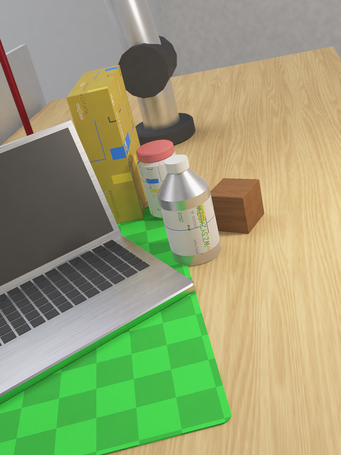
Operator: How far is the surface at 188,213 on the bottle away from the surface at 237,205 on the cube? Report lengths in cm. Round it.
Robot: 10 cm
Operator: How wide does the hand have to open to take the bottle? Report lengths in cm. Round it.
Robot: 7 cm
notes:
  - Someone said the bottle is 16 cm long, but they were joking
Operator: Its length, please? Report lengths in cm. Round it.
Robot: 15 cm
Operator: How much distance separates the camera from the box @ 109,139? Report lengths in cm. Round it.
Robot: 81 cm
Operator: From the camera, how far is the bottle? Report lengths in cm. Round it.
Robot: 68 cm
